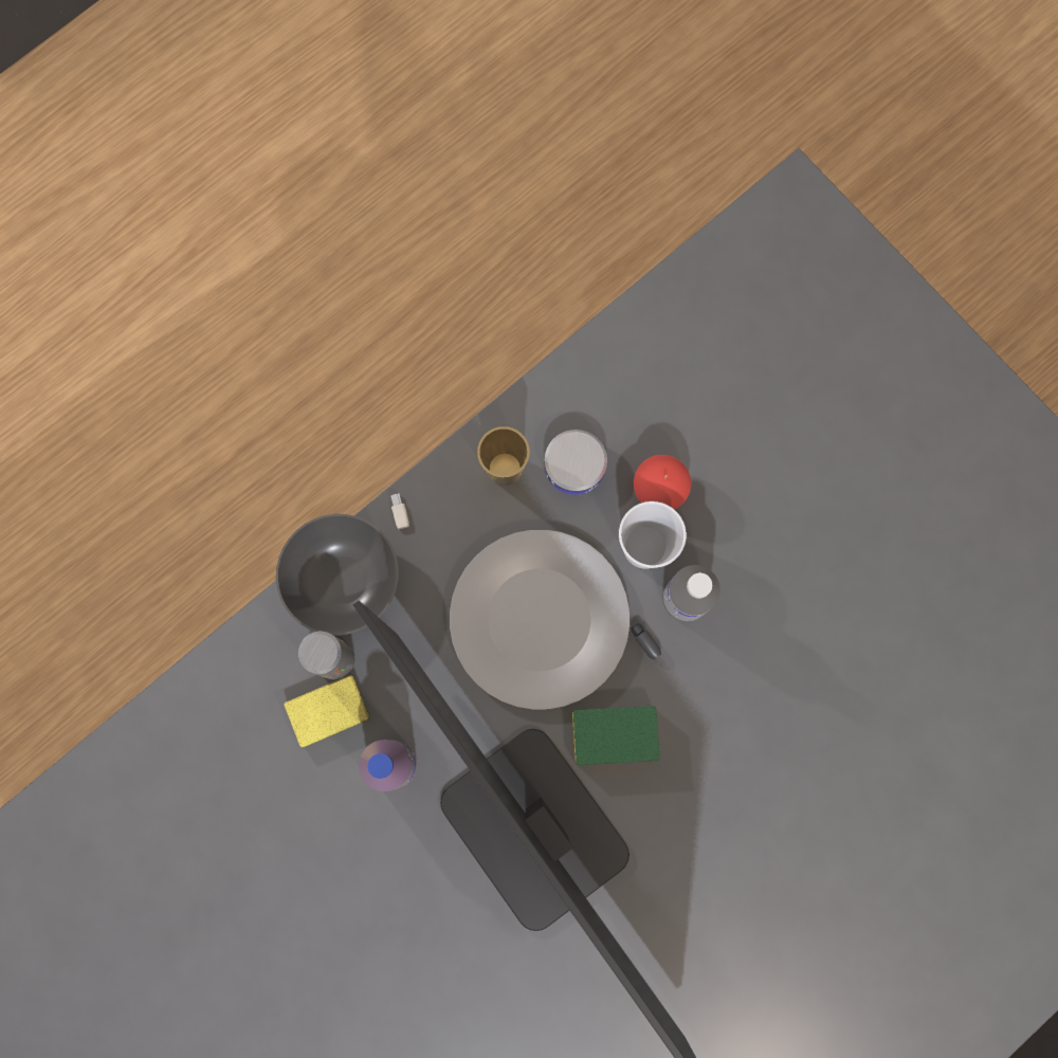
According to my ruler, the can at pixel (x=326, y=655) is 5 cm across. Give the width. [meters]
It's 0.05 m, as stated.
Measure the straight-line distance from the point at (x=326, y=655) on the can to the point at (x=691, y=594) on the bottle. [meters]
0.45 m
